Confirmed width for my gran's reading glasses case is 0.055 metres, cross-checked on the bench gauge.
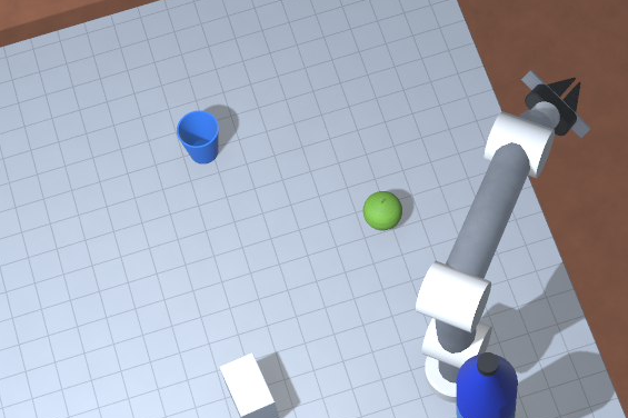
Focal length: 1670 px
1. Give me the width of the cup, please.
Approximately 0.07 metres.
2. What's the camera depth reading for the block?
Approximately 2.56 metres.
